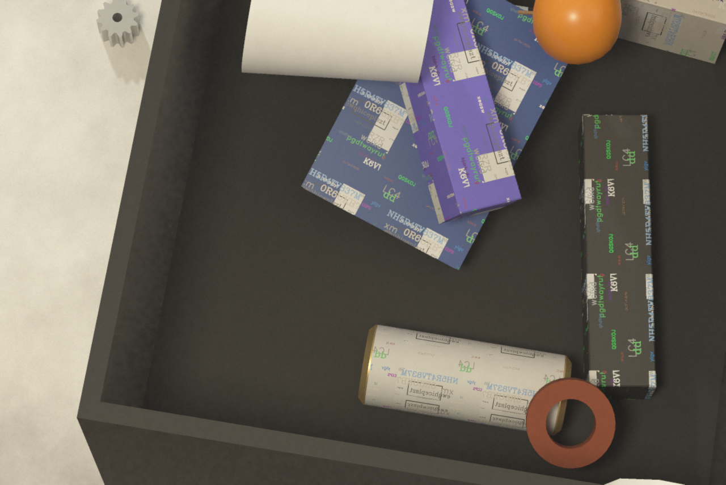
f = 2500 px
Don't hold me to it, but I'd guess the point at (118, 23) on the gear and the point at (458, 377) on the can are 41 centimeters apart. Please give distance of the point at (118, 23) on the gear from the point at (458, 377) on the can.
35 centimeters
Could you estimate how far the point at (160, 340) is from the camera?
167 centimeters
